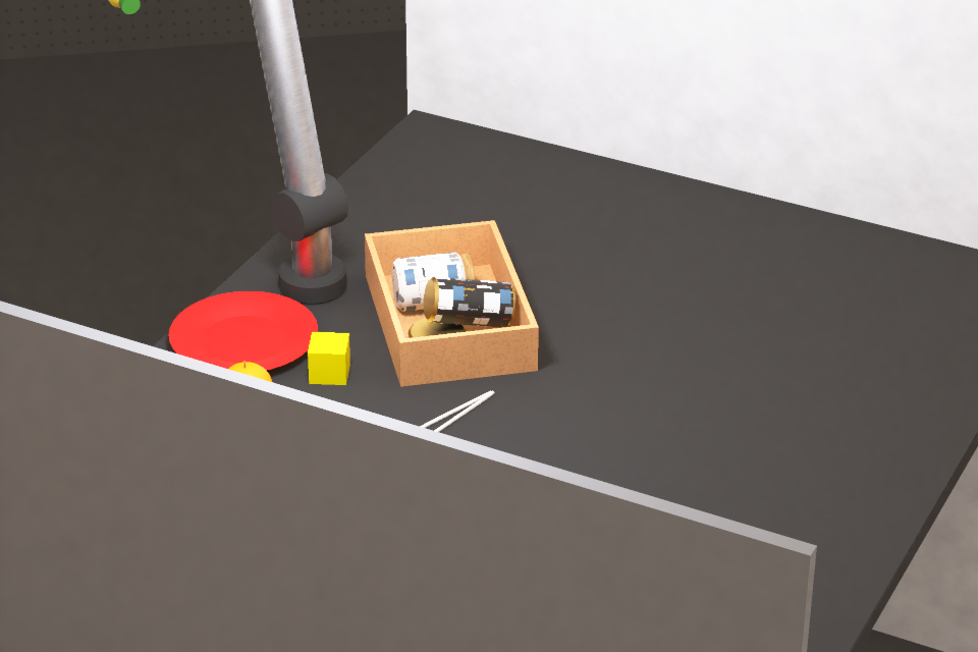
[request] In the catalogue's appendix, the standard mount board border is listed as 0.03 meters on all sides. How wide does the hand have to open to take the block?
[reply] 0.06 meters.
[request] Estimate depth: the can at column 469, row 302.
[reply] 3.64 meters.
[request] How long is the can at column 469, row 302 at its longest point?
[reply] 0.13 meters.
